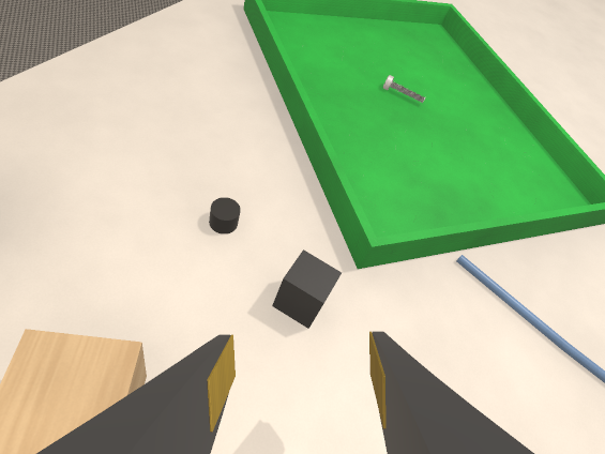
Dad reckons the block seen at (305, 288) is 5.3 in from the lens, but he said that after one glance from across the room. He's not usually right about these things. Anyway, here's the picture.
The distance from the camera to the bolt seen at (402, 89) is 13.7 in.
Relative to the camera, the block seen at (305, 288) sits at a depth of 7.7 in.
